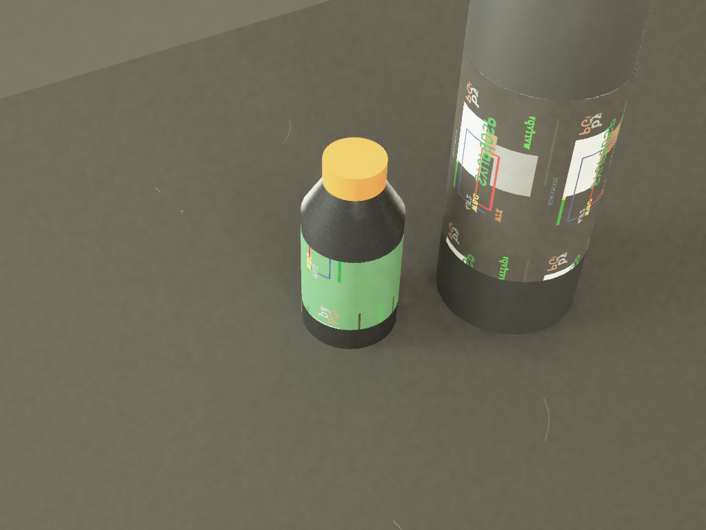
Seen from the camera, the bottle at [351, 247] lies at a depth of 0.472 m.
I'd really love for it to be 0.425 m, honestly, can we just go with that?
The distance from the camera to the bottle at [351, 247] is 0.472 m.
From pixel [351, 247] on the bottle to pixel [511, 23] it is 0.126 m.
